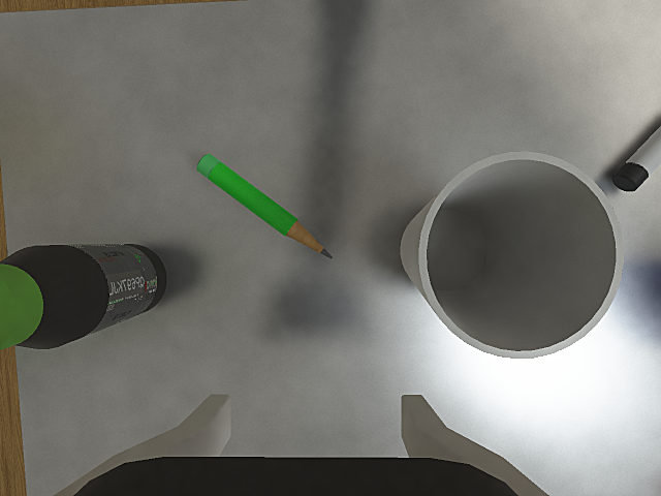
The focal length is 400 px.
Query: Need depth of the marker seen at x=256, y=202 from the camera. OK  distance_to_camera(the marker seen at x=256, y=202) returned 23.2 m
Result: I think there's been a mix-up: it looks like 23.2 centimetres, not 23.2 m.
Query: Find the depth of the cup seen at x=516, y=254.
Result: About 21.4 centimetres.
